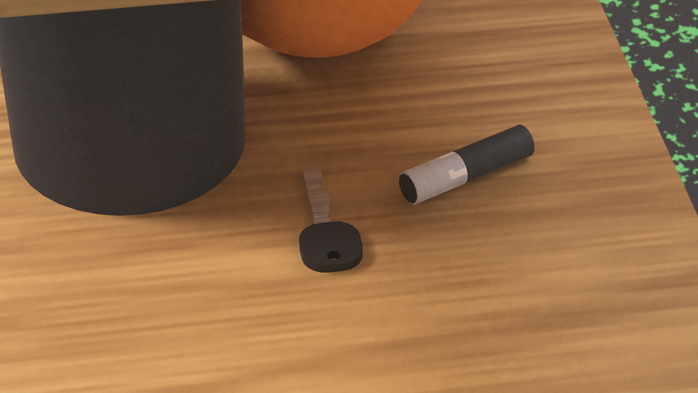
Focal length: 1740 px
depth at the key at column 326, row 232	51.3 centimeters
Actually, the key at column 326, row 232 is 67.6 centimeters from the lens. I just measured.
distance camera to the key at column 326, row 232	67.6 centimeters
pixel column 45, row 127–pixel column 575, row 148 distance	21.8 centimeters
